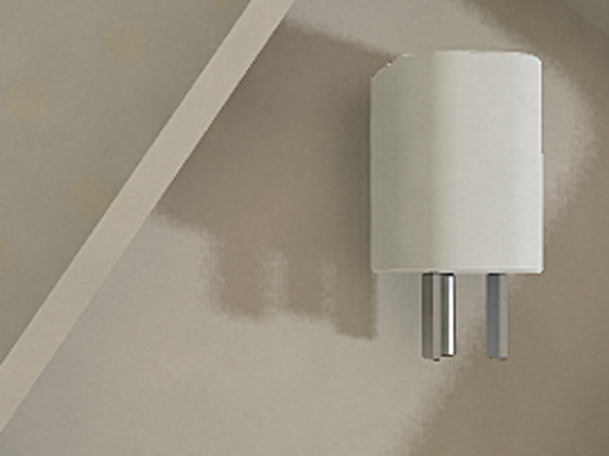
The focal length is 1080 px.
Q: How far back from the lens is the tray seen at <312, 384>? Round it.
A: Approximately 21 cm.
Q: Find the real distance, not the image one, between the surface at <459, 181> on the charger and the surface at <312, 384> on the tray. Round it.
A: Approximately 5 cm.
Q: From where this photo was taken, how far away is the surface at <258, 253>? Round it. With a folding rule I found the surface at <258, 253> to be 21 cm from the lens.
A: 21 cm.
